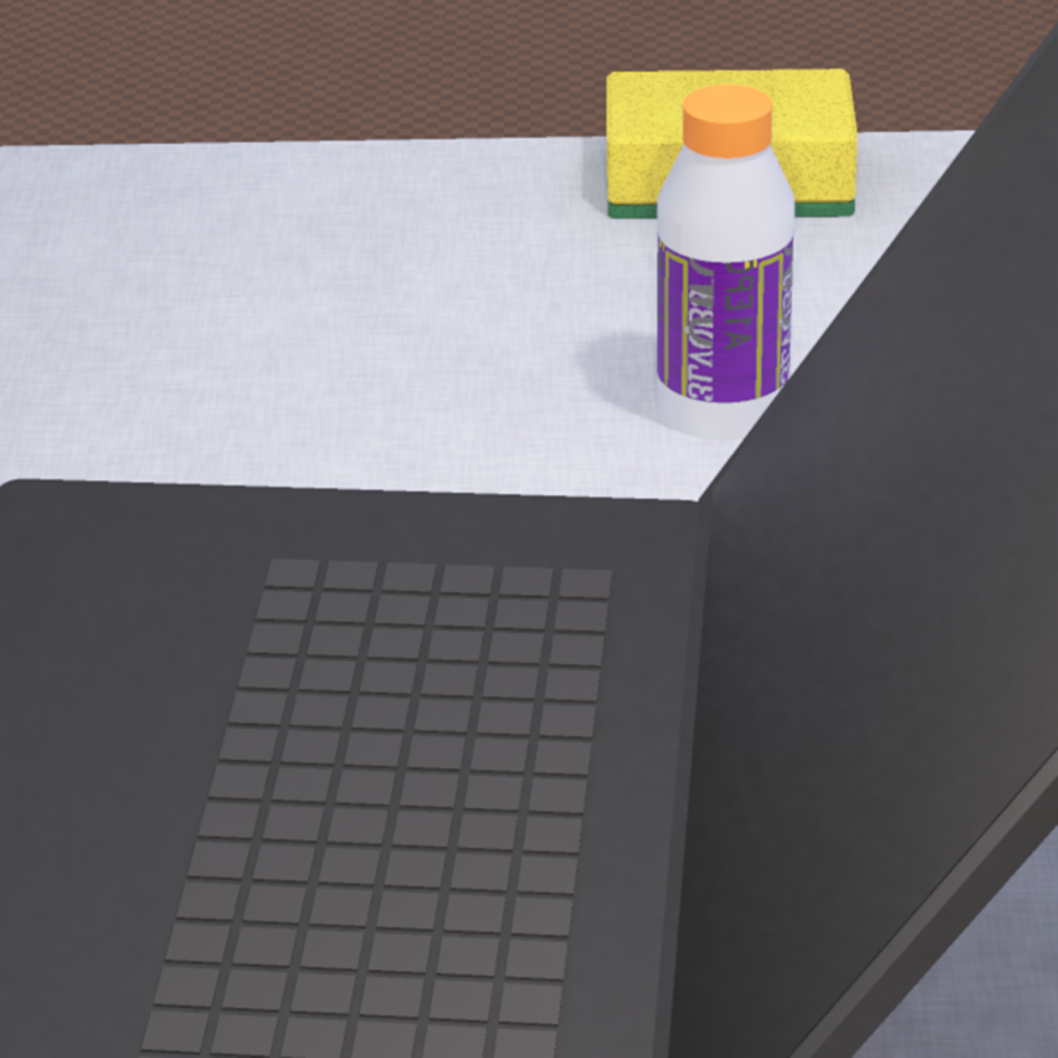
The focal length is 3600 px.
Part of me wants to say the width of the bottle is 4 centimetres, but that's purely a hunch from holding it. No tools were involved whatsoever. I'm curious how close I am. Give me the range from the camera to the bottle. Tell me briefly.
It's roughly 121.4 centimetres from the lens.
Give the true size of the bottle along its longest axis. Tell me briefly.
around 12.4 centimetres
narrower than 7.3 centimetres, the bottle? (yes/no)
yes
